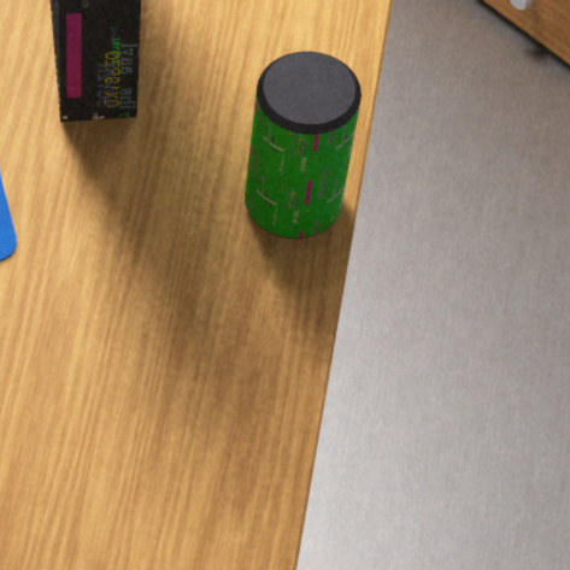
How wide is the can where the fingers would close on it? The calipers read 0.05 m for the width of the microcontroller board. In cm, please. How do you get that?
Depth ≈ 137.5 cm
Opposite edges: (251, 136), (350, 153)
Span in pixels = √((350 − 251)² + (153 − 136)²) = 100 px
Focal length ≈ 2140 px
Physical span = depth × span in pixels / focal length = 137.5 × 100 / 2140 = 6.4 cm
